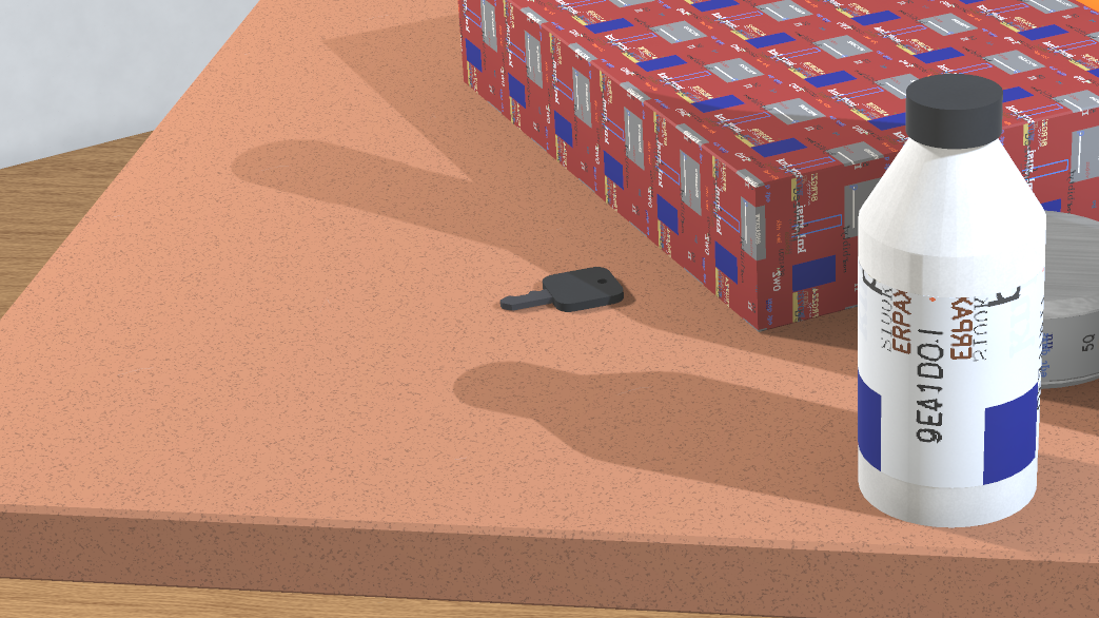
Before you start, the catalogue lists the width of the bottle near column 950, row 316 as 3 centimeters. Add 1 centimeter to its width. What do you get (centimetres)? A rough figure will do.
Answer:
It works out to 4 centimeters.
